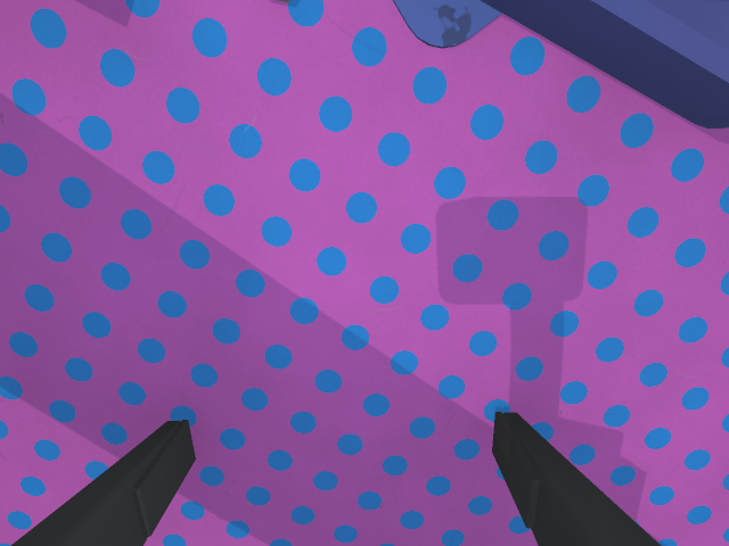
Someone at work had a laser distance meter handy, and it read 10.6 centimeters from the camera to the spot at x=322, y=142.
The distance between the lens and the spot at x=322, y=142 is 10.6 centimeters.
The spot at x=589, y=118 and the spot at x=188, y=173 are 12 centimeters apart.
